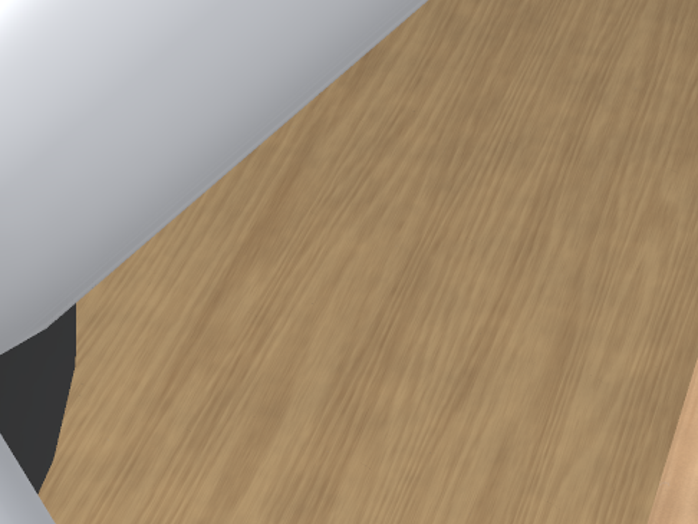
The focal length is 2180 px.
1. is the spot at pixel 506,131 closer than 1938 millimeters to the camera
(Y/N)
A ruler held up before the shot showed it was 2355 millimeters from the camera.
N
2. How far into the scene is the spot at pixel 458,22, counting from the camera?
2529 millimeters
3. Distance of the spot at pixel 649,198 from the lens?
2252 millimeters
